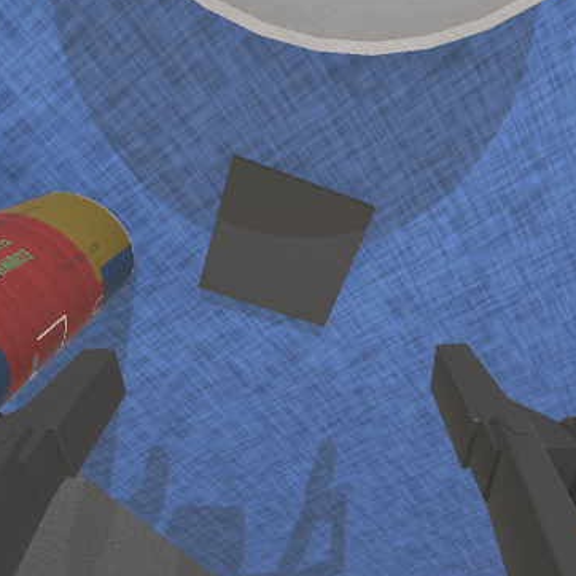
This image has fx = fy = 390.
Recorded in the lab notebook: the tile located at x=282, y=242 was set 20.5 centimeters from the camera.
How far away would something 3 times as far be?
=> 61.5 centimeters.
